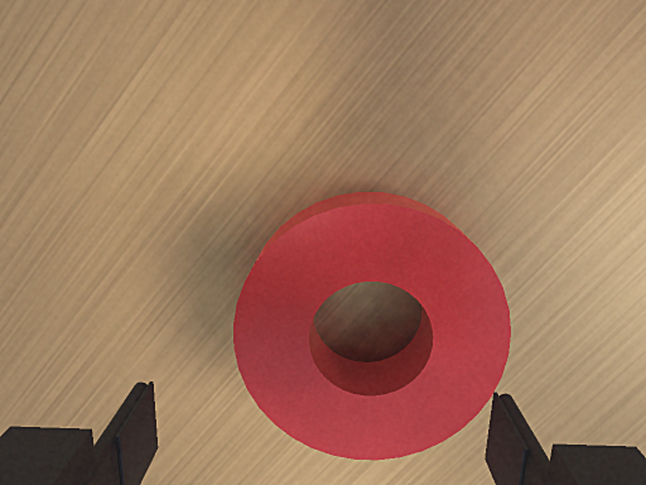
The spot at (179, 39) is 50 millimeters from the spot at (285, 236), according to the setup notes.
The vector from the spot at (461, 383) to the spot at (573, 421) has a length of 42 millimeters.
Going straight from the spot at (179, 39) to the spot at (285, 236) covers 50 millimeters.
